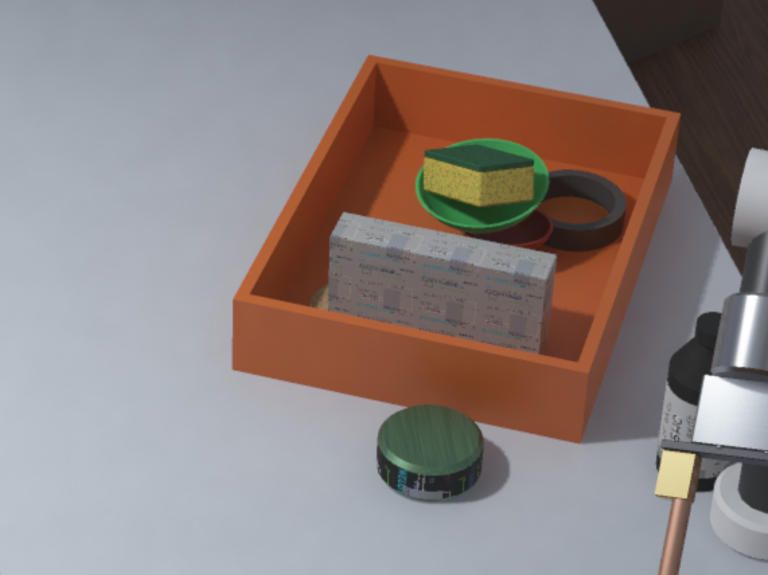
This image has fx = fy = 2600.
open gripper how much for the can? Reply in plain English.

The can measures 0.3 feet across.

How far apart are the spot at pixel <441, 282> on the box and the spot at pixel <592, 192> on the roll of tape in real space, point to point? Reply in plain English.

Going straight from the spot at pixel <441, 282> on the box to the spot at pixel <592, 192> on the roll of tape covers 0.9 feet.

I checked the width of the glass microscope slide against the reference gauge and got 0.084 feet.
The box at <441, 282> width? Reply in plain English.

Width-wise, the box at <441, 282> comes in at 0.3 feet.

